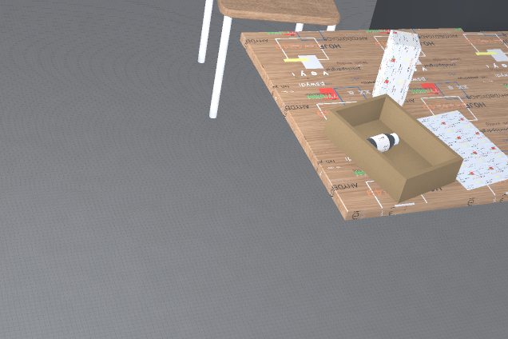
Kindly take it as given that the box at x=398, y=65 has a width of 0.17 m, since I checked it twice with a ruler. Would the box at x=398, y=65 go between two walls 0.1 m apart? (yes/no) no
